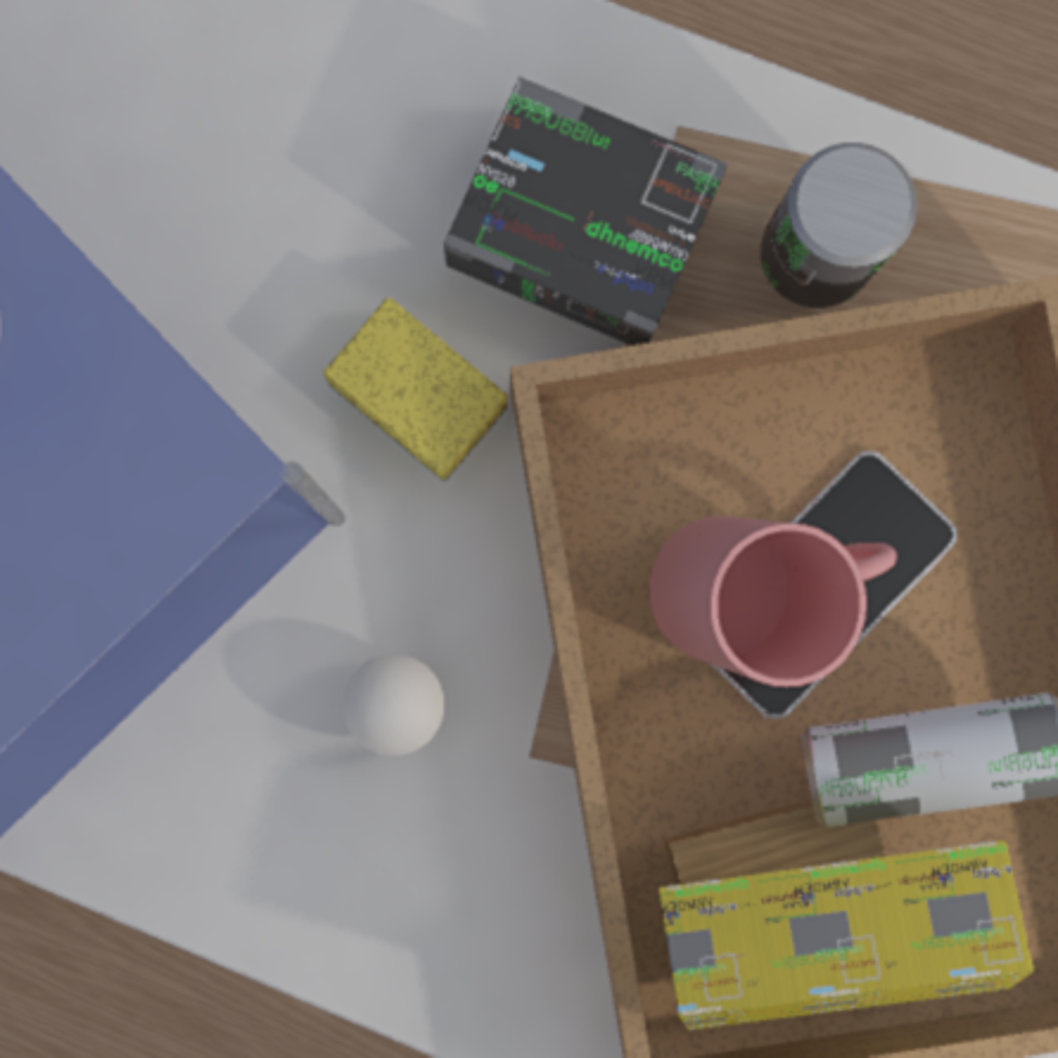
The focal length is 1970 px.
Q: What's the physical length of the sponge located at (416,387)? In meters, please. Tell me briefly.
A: 0.091 m, roughly.
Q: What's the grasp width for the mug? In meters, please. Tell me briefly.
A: Around 0.083 m across.
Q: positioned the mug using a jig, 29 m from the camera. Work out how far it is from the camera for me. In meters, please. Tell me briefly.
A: I think there's been a mix-up: it looks like 1.1 m, not 29 m.
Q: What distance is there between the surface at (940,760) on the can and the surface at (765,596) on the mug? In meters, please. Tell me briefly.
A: roughly 0.14 m
